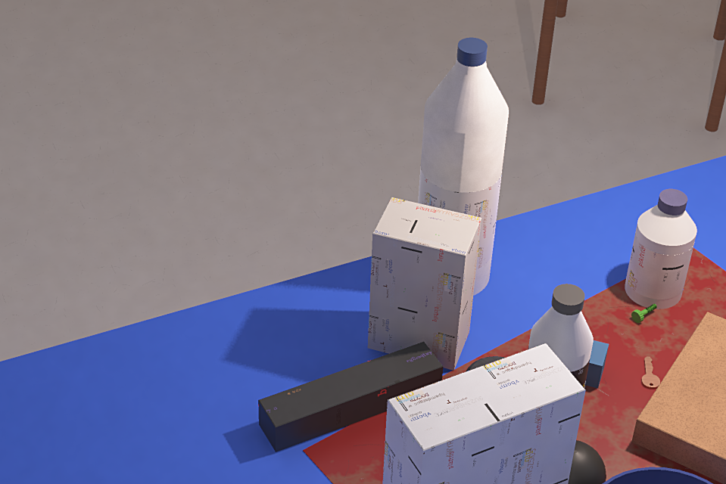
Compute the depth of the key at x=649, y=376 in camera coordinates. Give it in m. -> 1.51
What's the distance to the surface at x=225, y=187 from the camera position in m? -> 2.89
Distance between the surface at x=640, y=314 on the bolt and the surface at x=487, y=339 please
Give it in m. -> 0.17
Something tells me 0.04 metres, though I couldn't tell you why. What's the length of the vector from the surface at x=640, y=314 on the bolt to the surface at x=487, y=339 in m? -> 0.17
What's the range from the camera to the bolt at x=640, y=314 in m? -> 1.57
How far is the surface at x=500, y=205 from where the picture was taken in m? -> 2.87
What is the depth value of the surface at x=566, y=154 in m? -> 3.01
